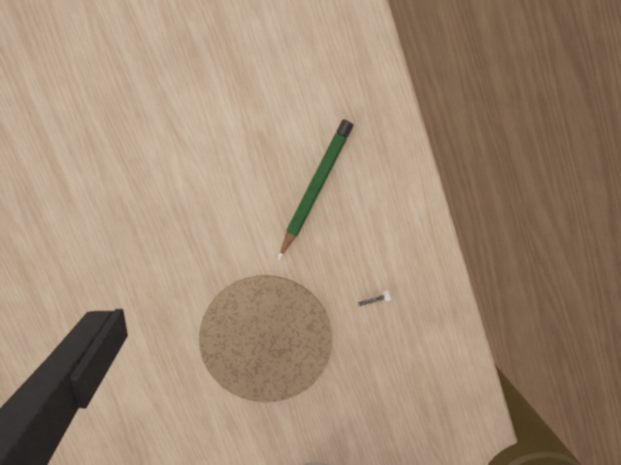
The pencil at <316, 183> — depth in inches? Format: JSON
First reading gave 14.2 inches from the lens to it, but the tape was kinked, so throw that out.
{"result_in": 15.1}
